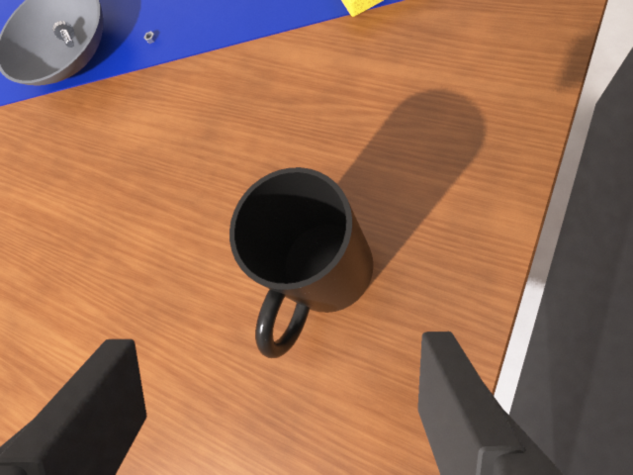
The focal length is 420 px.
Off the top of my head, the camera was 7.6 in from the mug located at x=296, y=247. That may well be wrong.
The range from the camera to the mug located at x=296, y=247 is 12.5 in.
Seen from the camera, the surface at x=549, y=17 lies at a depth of 12.9 in.
